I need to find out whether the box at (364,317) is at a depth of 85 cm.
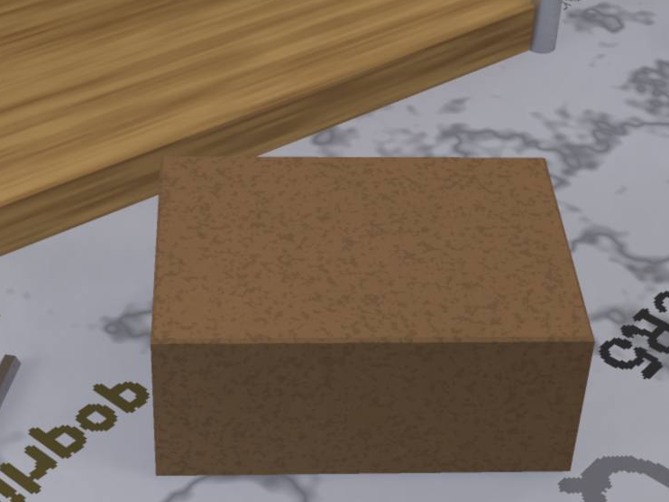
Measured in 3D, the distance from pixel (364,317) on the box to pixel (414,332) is 1 cm.
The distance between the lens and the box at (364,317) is 35 cm.
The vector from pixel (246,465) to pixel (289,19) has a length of 18 cm.
